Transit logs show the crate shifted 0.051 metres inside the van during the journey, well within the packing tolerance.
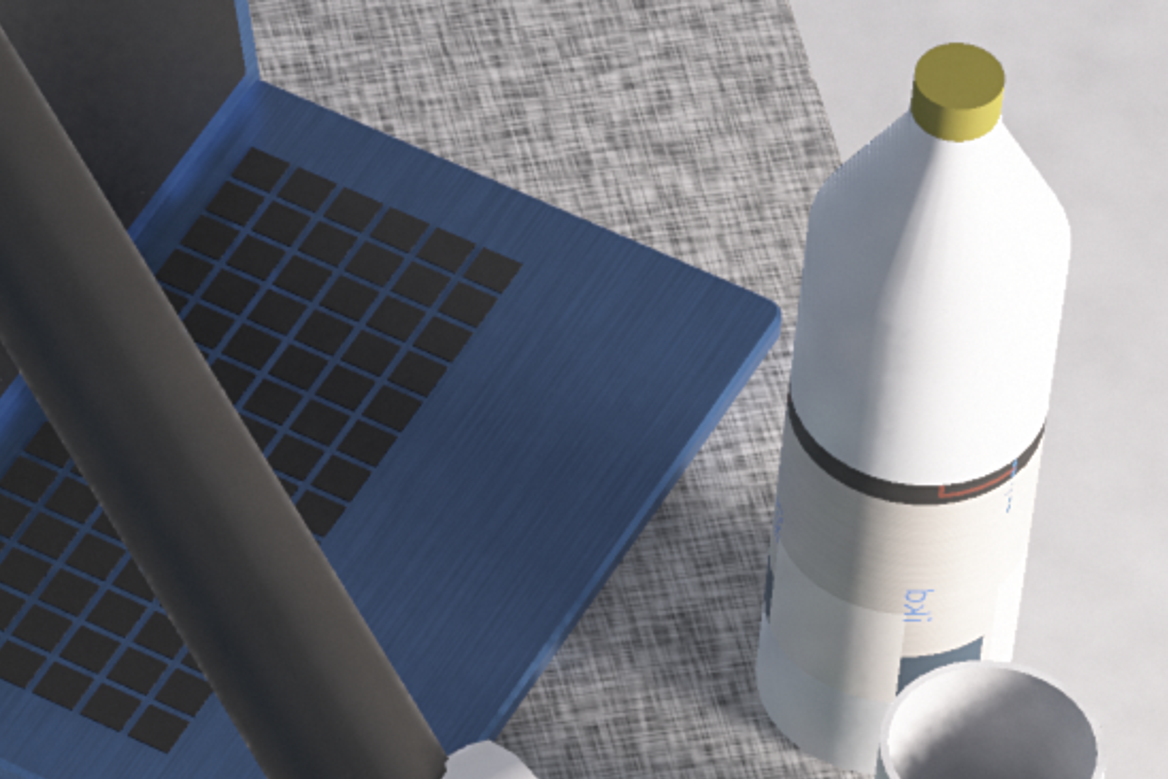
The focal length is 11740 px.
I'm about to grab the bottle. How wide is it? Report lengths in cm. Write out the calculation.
Distance from the camera ≈ 396.5 cm
Opposite edges: (788, 390), (1043, 426)
Size in pixels = √((1043 − 788)² + (426 − 390)²) = 258 px
Physical size = distance from the camera × size in pixels ÷ focal length = 396.5 × 258 ÷ 11740 = 8.7 cm
